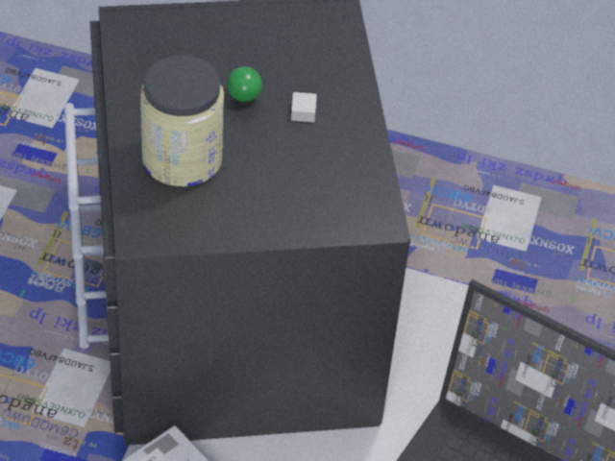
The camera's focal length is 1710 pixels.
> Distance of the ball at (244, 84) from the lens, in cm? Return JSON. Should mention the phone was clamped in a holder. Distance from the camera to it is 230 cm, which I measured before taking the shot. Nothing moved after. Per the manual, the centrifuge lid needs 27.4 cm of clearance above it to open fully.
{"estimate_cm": 230}
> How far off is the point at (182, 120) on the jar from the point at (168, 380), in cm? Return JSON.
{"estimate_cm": 41}
